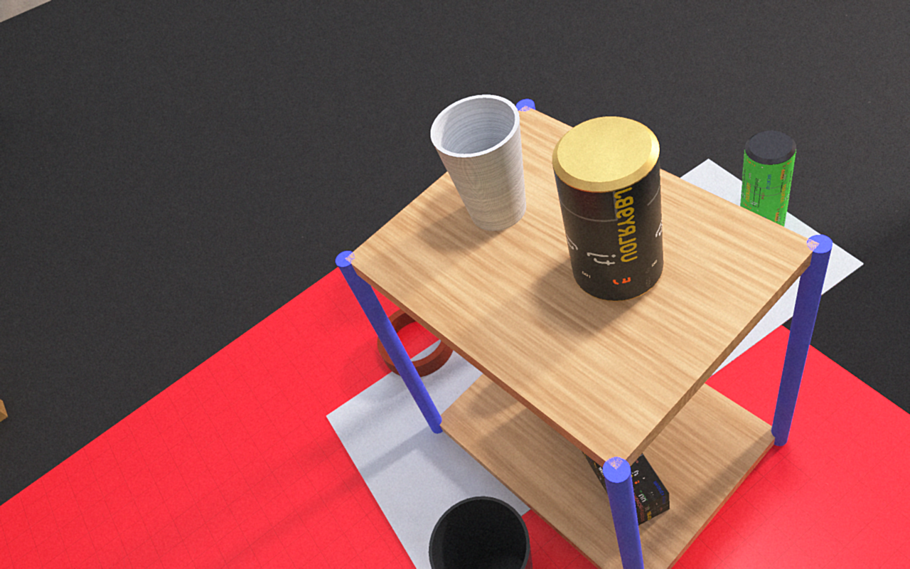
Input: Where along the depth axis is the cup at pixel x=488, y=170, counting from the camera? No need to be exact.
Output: Estimated at 0.55 meters.
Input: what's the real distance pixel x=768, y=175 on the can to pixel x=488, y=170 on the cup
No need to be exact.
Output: roughly 0.43 meters
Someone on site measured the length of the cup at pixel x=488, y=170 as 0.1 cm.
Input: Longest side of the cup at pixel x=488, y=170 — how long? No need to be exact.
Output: About 0.1 meters, going by the photo. Is 0.1 cm a typo?
